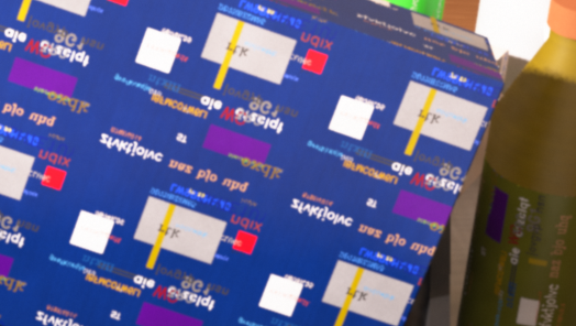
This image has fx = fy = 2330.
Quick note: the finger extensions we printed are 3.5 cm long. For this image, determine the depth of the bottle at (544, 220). about 103.9 cm
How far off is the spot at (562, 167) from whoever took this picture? about 102.6 cm
